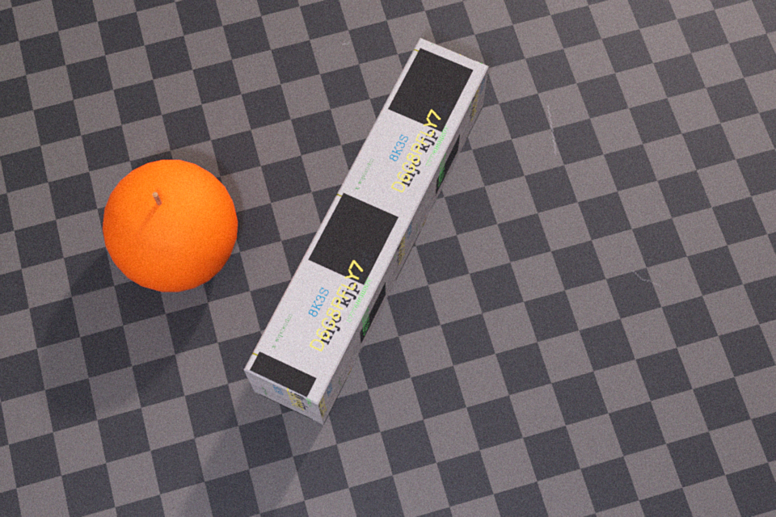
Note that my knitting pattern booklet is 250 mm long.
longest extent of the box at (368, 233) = 192 mm.
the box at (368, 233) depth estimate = 562 mm.
